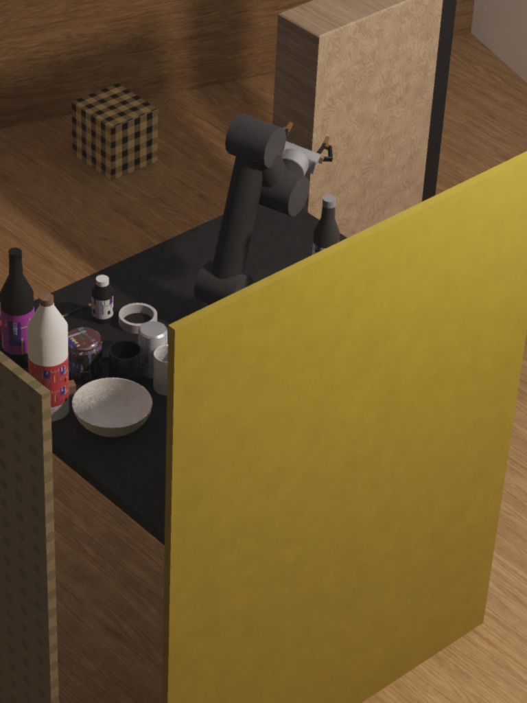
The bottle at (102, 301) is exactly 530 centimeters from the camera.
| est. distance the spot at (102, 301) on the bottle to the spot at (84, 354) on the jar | 25 centimeters. |
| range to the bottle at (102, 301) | 530 centimeters. |
